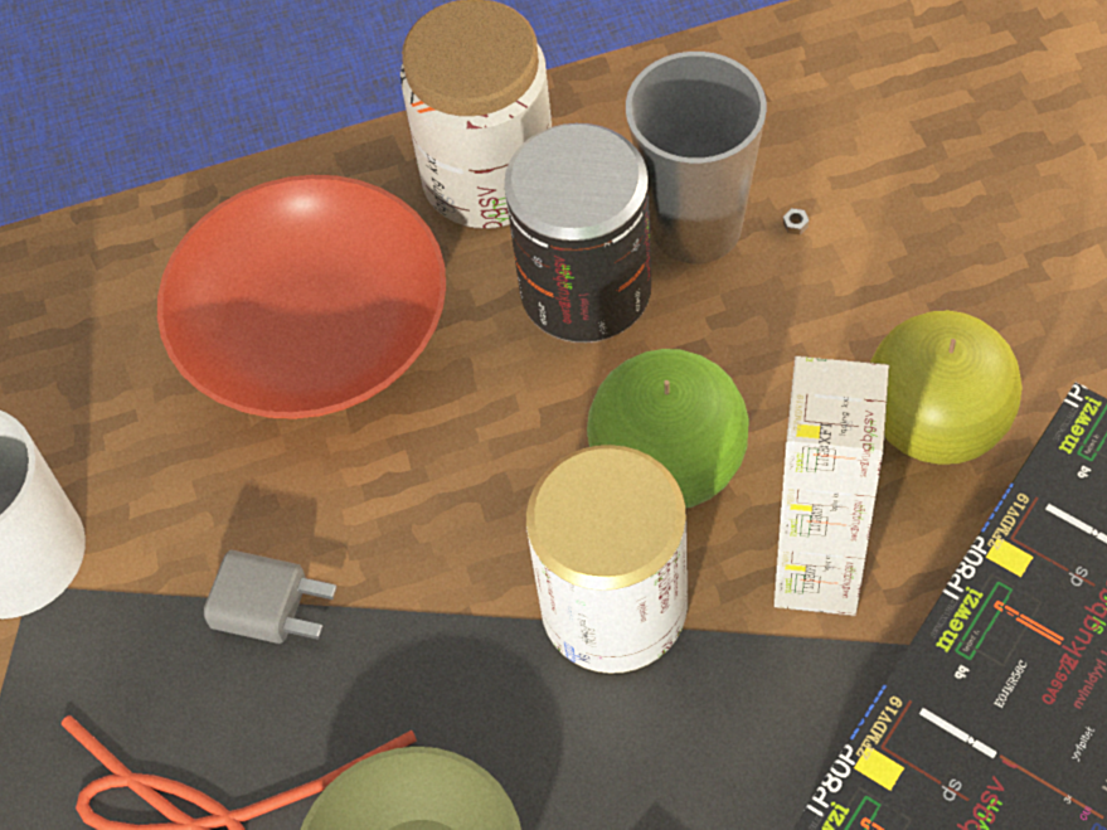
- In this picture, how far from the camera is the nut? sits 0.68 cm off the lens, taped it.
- That 0.68 cm doesn't fit this picture. I'd estimate 111.7 cm.
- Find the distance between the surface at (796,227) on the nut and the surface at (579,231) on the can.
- 17 cm
